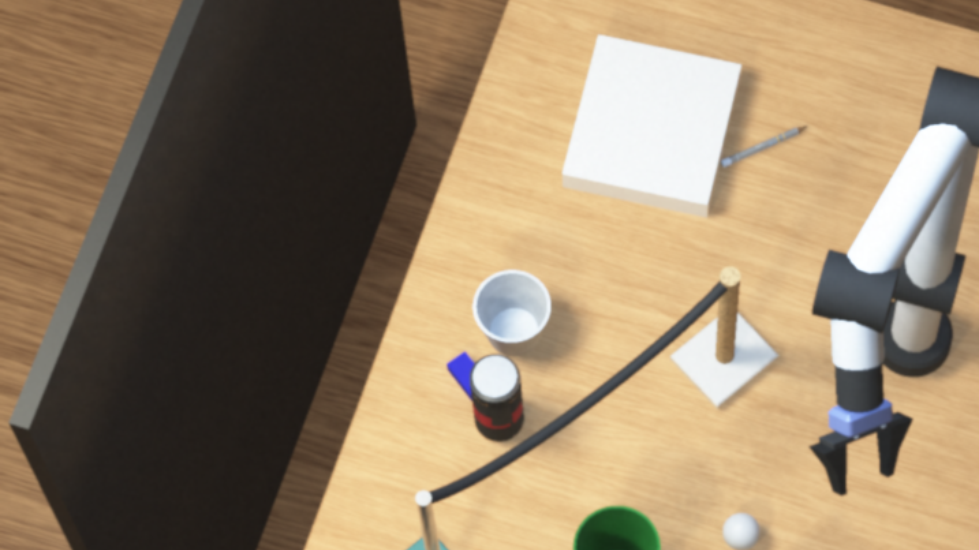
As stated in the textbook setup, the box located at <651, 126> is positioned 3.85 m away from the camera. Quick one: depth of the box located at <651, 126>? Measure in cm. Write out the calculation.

Depth = 385.0 cm (your figure)
So the depth is 385.0 cm.
